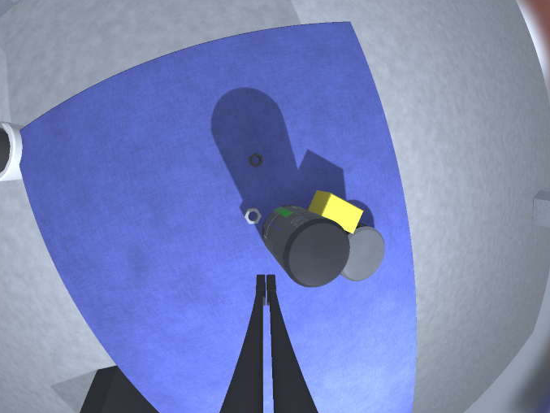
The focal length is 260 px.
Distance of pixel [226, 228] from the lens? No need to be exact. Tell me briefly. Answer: Pixel [226, 228] sits about 33 cm away.
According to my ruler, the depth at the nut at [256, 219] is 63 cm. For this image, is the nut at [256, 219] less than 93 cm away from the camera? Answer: Yes.
